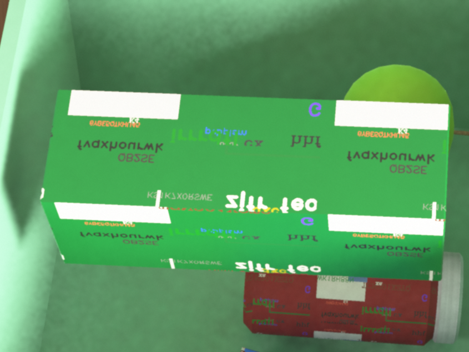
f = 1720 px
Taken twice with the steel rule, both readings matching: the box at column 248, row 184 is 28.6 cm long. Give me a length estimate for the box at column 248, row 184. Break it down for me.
Real size ≈ 28.6 cm (from the question)
Answer: 28.6 cm
